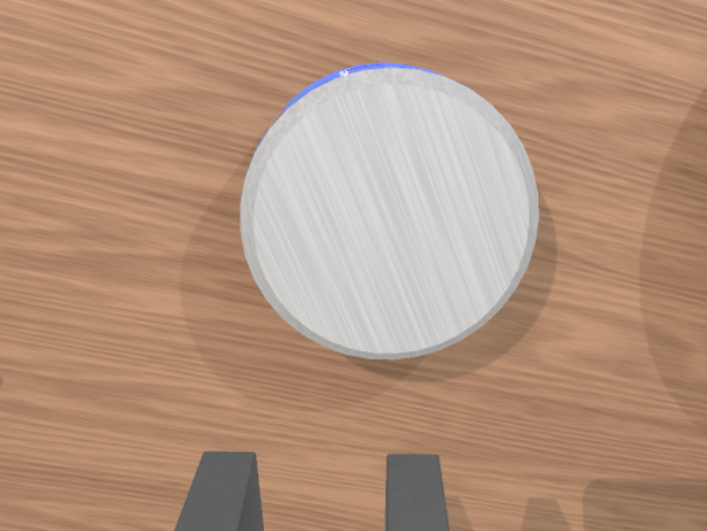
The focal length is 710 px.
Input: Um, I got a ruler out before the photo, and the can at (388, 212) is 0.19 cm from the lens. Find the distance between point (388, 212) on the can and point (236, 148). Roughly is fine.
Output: 0.06m
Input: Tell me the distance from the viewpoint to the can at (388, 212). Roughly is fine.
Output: That 0.19 cm doesn't fit this picture. I'd estimate 0.19m.
